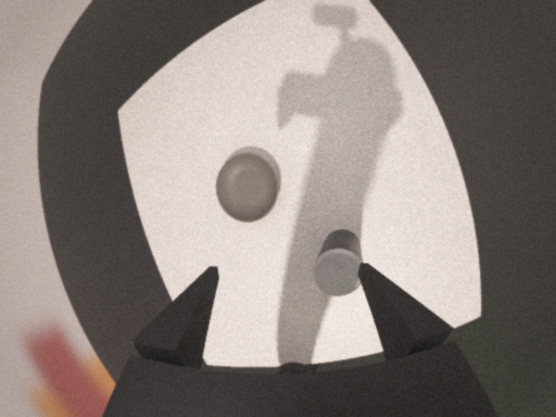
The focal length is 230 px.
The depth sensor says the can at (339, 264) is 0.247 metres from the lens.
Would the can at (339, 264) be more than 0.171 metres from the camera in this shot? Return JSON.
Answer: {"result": true}
